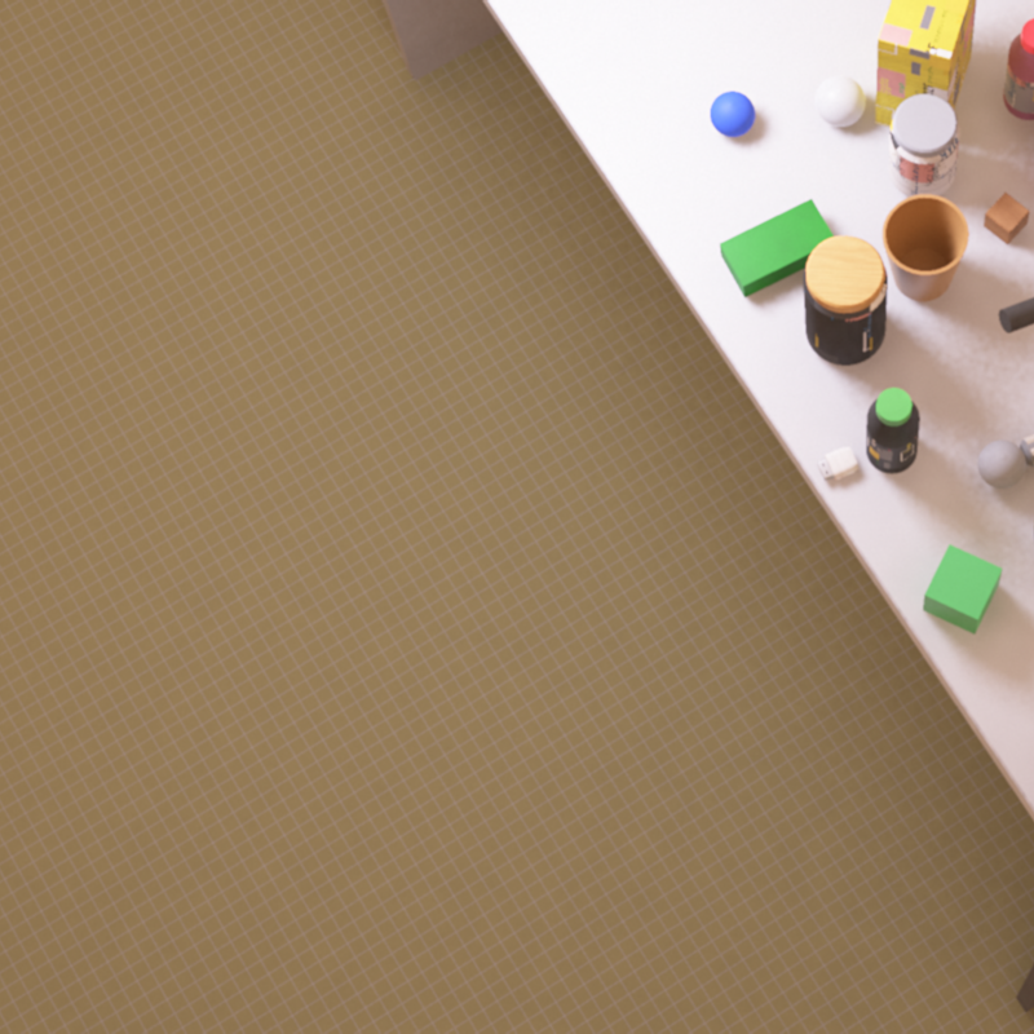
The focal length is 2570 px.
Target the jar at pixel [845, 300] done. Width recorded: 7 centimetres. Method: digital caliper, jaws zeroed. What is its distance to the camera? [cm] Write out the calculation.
Actual span = 7.0 cm (your figure)
Opposite edges: (804, 300), (886, 300)
Span in the image = 886 - 804 = 82 px
Distance from the camera = focal length * actual span / span in the image = 2570 * 7.0 / 82 = 219.4 cm
